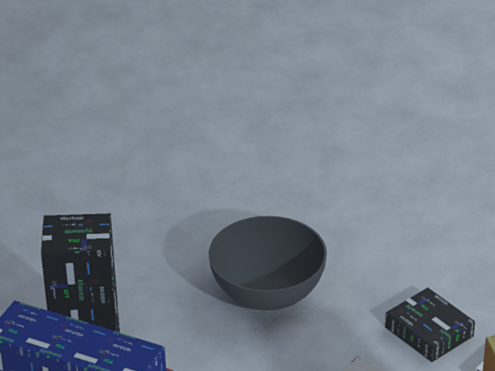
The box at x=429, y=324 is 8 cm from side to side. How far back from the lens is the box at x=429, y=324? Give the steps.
Physical span: about 8.0 cm (your figure)
Edges: (401, 303), (458, 345)
Apparent span = sqrt((458 - 401)^2 + (345 - 303)^2) = 71 px
Focal length: about 1850 px
Distance = focal length * physical span / apparent span = 1850 * 8.0 / 71 = 208.5 cm
